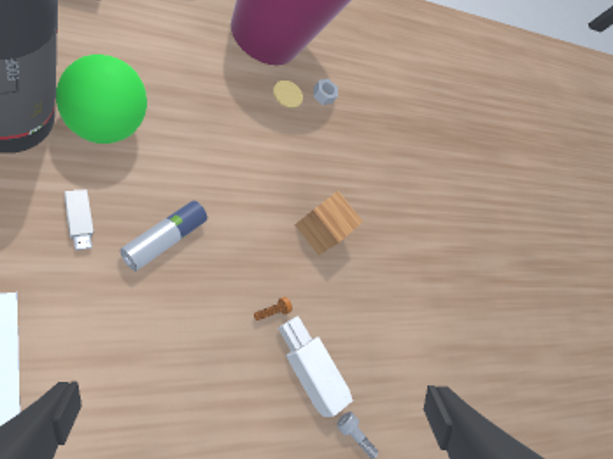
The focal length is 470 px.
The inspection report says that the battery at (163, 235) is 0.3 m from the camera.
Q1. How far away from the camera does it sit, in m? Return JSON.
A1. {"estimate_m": 0.3}

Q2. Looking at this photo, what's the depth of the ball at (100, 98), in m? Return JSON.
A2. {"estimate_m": 0.274}

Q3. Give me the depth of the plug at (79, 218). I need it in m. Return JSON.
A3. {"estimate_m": 0.287}

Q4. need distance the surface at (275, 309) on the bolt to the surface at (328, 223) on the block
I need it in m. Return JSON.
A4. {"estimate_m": 0.073}

